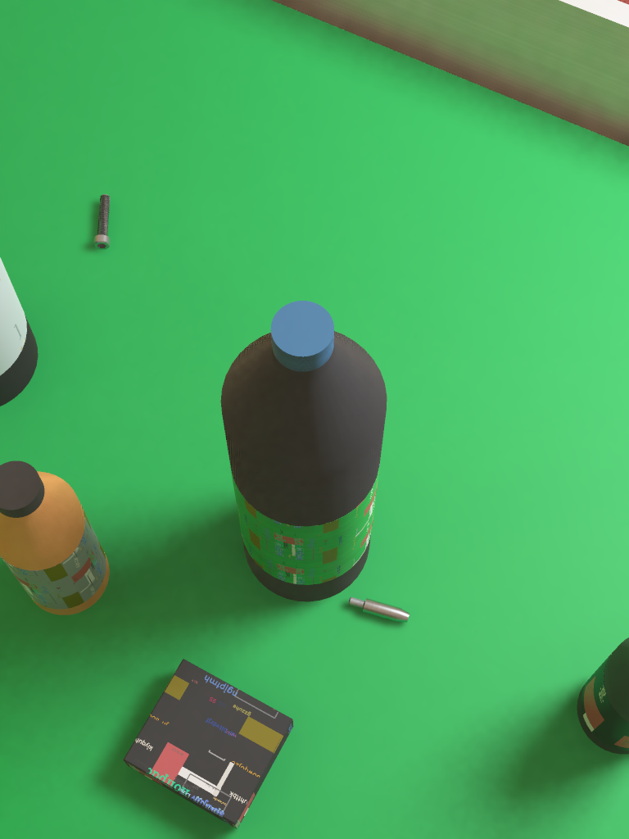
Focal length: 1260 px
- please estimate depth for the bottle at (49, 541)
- Approx. 744mm.
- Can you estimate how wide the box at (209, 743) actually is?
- Approx. 83mm.
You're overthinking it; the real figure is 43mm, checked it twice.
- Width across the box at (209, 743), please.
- 43mm.
